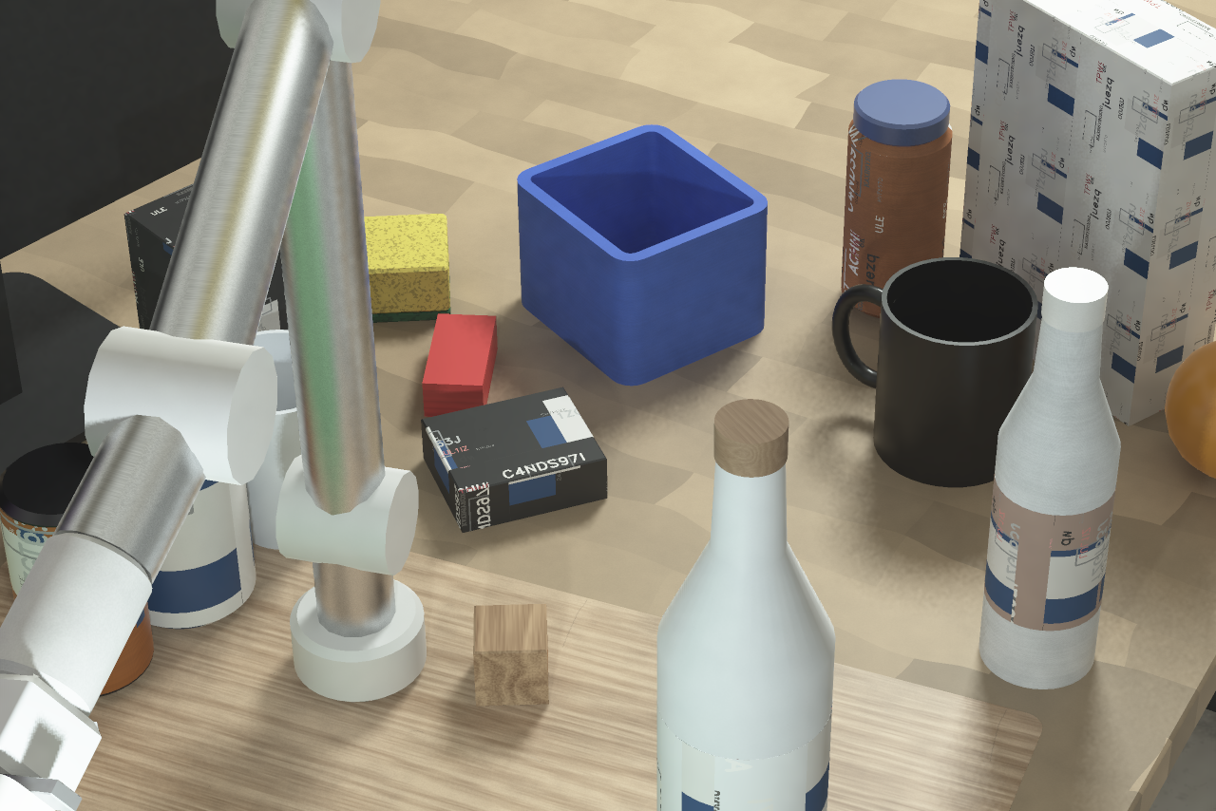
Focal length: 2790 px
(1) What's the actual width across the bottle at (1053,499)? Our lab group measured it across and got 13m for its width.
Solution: 13m can't be right. It looks like about 0.06m.
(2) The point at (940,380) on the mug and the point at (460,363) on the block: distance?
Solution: 0.29m
